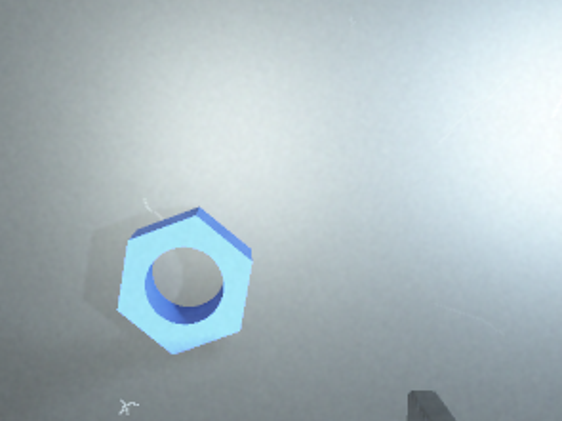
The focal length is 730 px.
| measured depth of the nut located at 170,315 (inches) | 9.1 |
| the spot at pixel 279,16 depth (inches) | 9.2 |
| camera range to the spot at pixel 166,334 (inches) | 8.9 |
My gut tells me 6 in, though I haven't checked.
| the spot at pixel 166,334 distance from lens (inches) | 8.9 |
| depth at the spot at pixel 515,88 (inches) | 9.5 |
